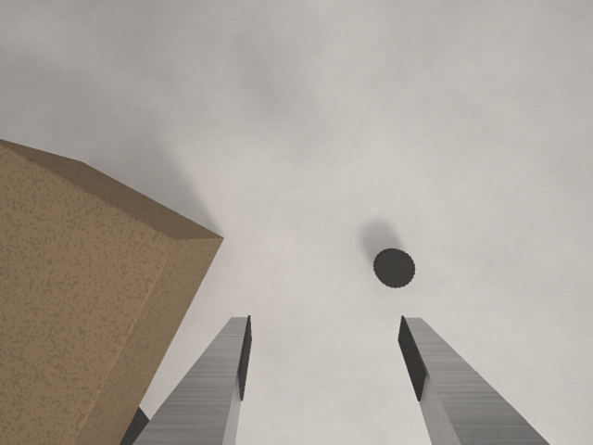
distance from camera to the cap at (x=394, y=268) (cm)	19.7
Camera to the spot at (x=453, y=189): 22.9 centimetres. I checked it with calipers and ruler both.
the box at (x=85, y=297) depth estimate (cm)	17.7
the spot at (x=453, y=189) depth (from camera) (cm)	22.9
